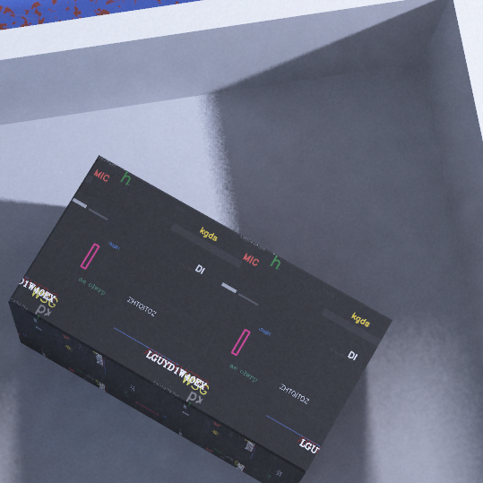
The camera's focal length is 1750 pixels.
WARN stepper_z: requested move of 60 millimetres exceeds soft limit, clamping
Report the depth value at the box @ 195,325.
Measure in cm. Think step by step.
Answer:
True span ≈ 12.2 cm
Edge pixels: (46, 240), (341, 409)
Span in the image = sqrt((341 - 46)^2 + (409 - 240)^2) = 340 px
Distance from the camera = focal length * true span / span in the image = 1750 * 12.2 / 340 = 62.8 cm
